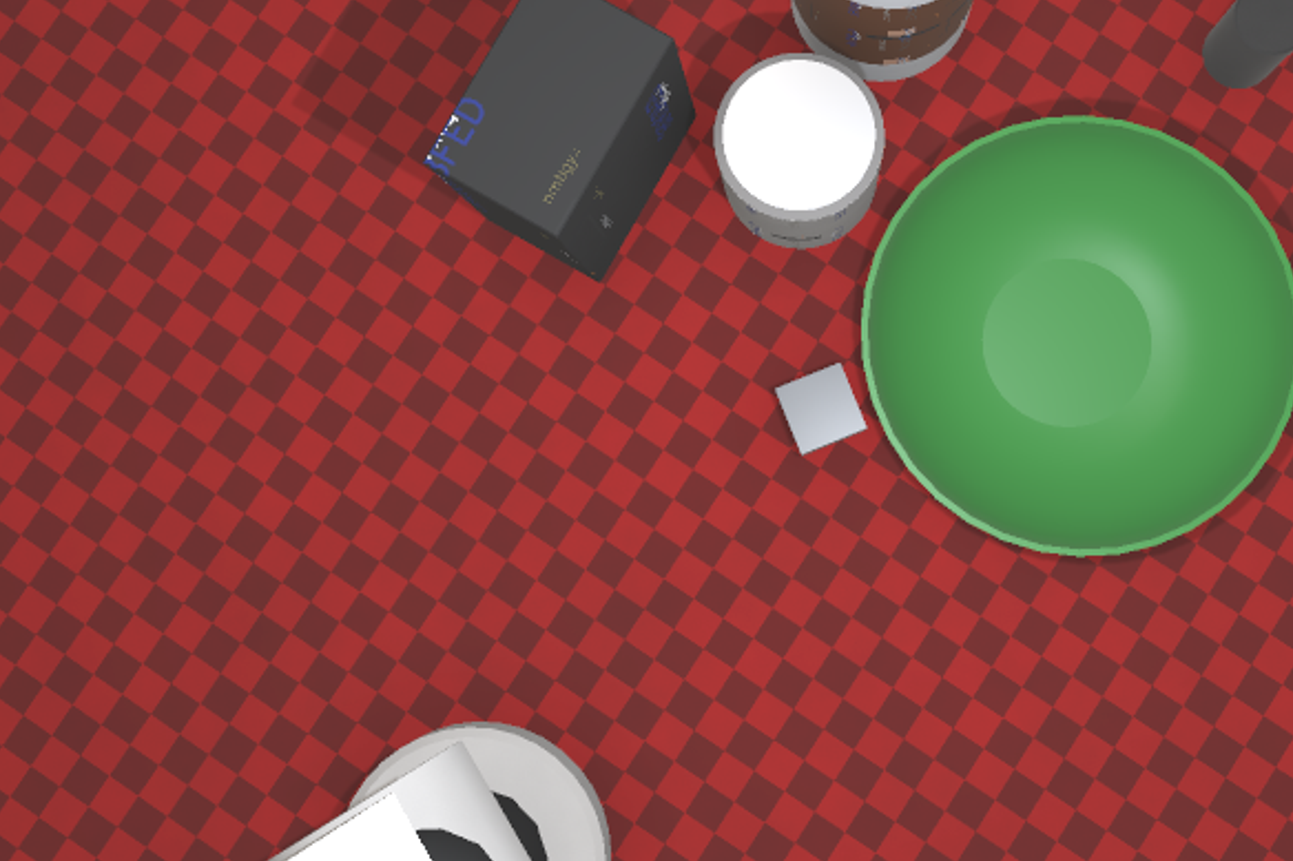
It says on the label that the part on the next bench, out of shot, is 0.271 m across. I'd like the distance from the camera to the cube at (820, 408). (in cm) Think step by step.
Actual size ≈ 3.2 cm
Edges: (788, 422), (854, 396)
Size in pixels = √((854 - 788)² + (422 - 396)²) = 71 px
Focal length ≈ 2180 px
Distance from the camera = focal length × actual size / size in pixels = 2180 × 3.2 / 71 = 98.3 cm
